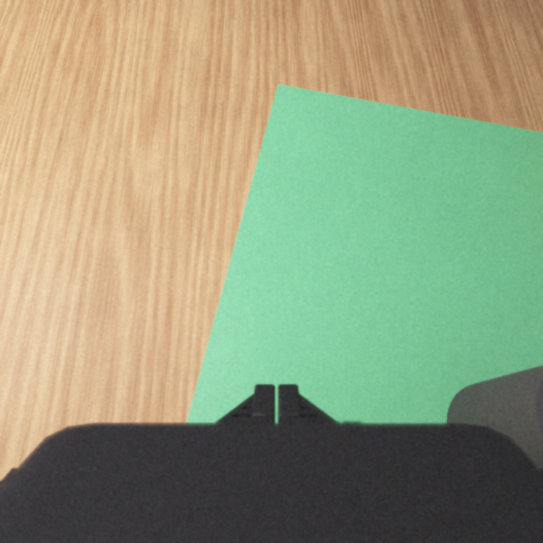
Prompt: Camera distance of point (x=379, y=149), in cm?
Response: About 21.7 cm.

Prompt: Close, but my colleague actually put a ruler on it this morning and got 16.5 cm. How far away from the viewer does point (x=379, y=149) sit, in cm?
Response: 16.5 cm.

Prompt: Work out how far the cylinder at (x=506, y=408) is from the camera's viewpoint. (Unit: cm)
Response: About 9.6 cm.

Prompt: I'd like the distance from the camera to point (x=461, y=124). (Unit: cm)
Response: About 17.1 cm.

